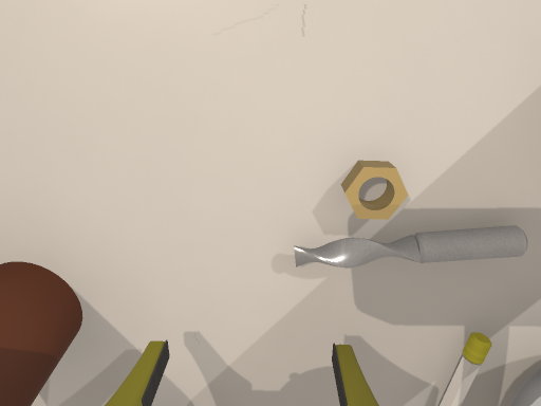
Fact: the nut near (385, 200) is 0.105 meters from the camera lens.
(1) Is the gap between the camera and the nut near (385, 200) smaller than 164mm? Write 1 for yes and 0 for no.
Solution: 1
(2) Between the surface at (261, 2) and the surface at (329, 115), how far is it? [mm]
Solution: 35
